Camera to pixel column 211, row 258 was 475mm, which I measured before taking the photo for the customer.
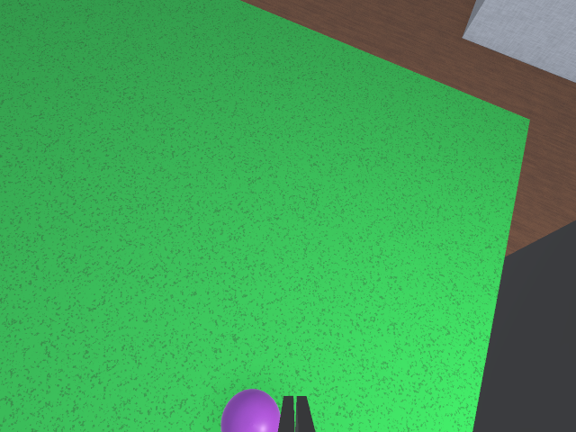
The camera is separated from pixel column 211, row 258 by 475mm.
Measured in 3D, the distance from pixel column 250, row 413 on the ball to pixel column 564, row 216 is 1622mm.
